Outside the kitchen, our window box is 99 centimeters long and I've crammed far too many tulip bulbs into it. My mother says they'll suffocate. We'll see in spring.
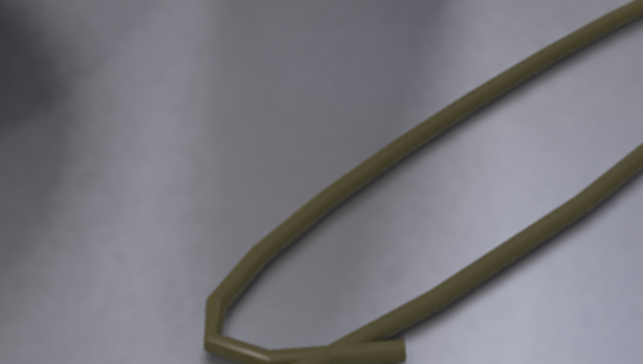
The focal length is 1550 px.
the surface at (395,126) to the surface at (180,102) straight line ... 4.4 centimeters
